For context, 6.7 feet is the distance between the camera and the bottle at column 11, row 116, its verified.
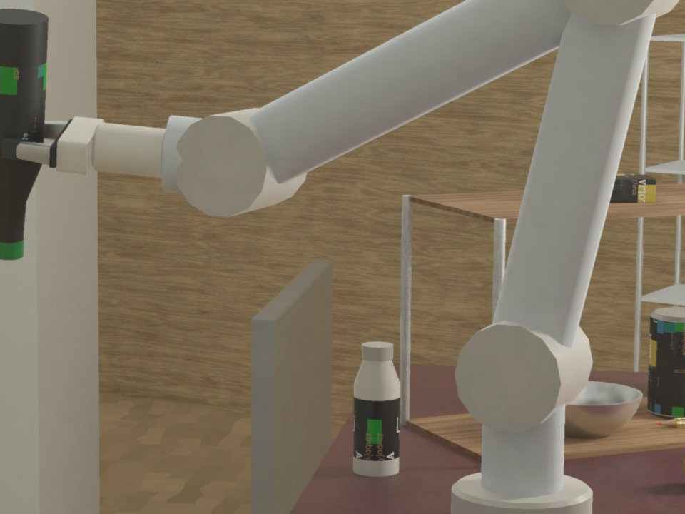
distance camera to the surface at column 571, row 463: 7.1 feet
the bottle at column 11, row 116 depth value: 6.7 feet
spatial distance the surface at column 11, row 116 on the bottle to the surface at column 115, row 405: 12 feet
